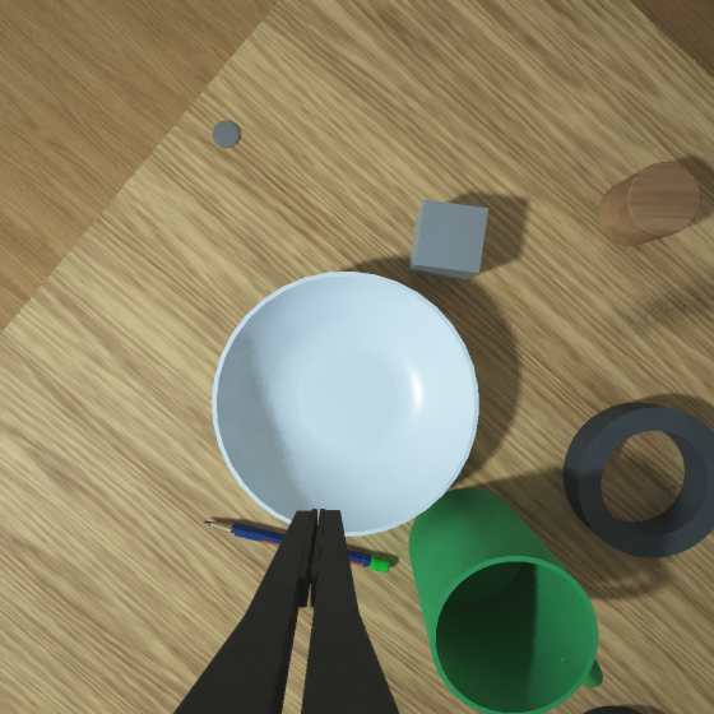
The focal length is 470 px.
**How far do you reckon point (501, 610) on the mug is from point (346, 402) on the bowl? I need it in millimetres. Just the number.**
188

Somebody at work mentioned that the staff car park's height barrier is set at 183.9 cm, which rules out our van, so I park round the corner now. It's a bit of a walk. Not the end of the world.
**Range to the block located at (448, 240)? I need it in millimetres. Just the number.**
306

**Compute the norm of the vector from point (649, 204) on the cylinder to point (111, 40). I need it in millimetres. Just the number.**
1195

